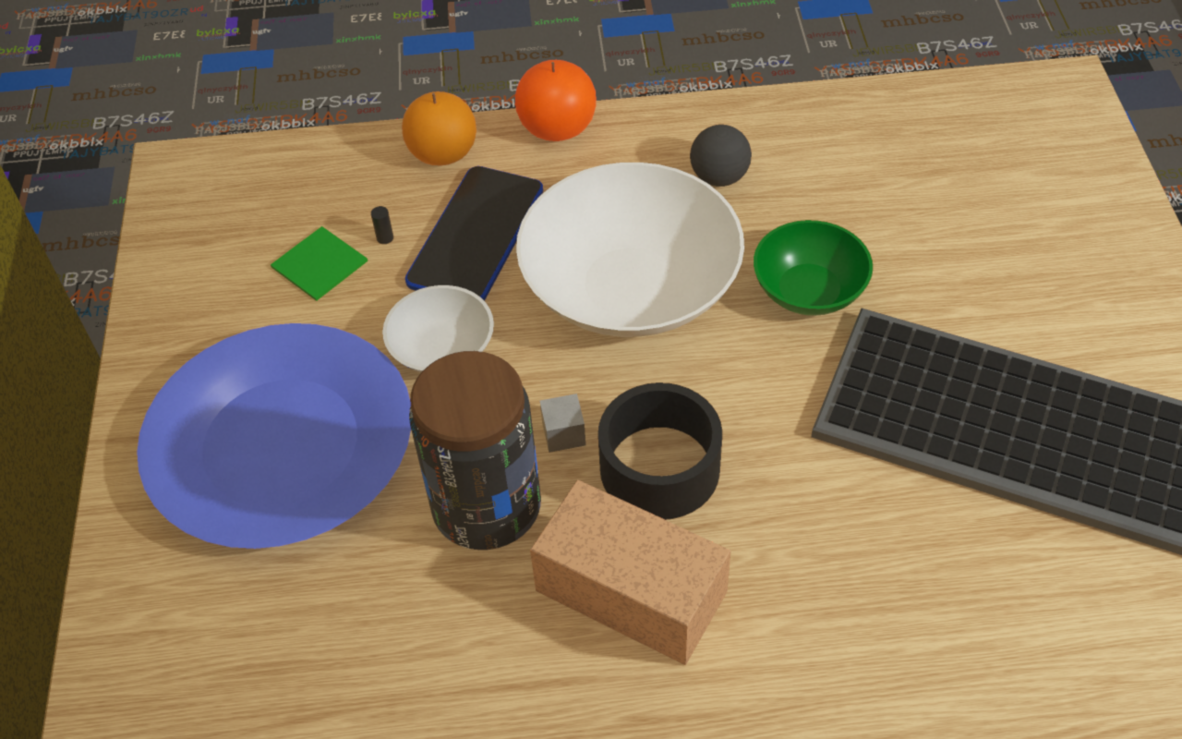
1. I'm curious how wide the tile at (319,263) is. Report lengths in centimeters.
5.8 centimeters
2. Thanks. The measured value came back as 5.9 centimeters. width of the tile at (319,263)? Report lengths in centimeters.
5.9 centimeters
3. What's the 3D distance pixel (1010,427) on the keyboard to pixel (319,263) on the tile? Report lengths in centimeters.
59.4 centimeters
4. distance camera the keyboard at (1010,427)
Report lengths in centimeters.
105.4 centimeters
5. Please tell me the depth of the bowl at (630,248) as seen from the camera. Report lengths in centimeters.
119.8 centimeters
